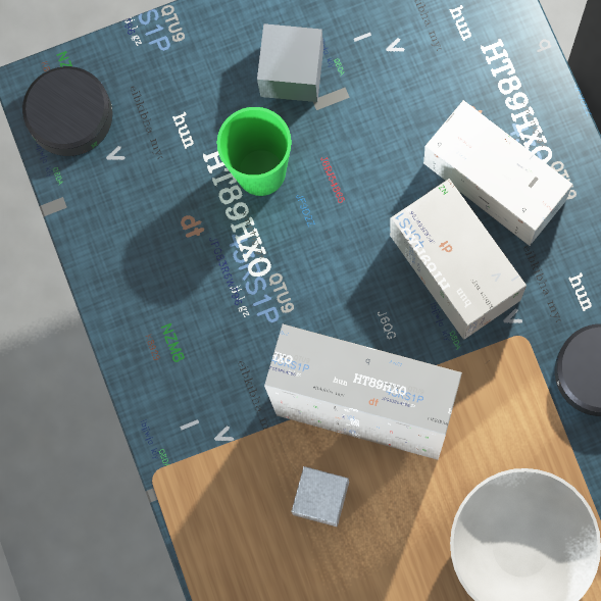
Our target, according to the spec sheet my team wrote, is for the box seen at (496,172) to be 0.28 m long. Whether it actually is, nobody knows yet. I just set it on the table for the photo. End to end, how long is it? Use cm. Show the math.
Depth ≈ 174.5 cm
Edges: (440, 128), (552, 216)
Size in pixels = √((552 − 440)² + (216 − 128)²) = 142 px
Focal length ≈ 1820 px
Real size = depth × size in pixels ÷ focal length = 174.5 × 142 ÷ 1820 = 13.6 cm
